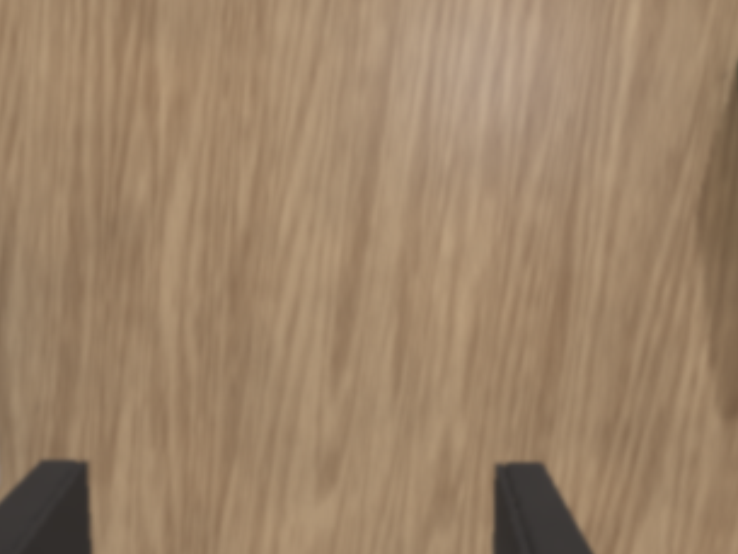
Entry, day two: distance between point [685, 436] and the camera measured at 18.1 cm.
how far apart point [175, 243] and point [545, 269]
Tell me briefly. 7.5 cm
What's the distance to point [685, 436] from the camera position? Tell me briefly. No need to estimate: it's 18.1 cm.
